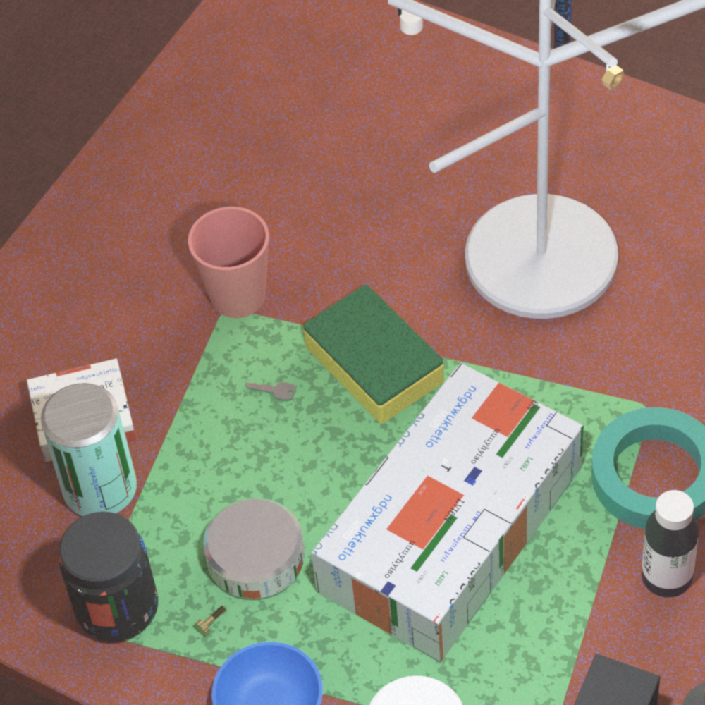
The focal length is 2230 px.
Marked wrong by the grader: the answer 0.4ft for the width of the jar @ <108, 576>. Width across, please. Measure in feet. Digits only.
0.2

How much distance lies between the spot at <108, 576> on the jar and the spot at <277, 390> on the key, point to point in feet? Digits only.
1

